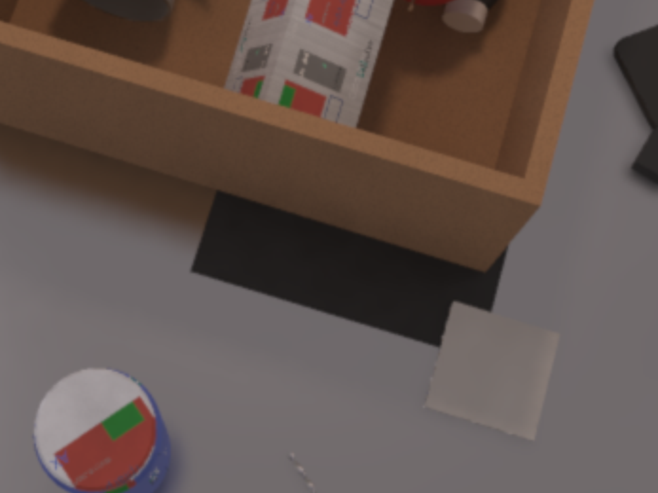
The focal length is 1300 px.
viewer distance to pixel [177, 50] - 38 inches
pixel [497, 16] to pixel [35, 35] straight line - 15 inches
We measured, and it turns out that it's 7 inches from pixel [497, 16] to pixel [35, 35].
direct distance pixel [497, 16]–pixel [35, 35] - 7 inches
